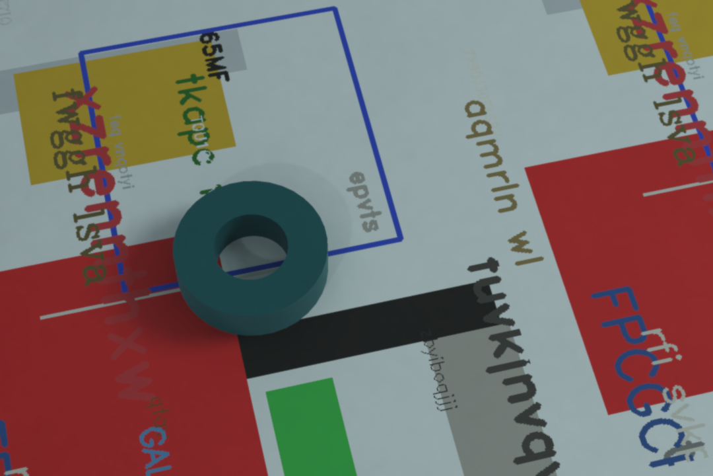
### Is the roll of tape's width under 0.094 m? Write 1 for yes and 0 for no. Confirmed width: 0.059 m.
1

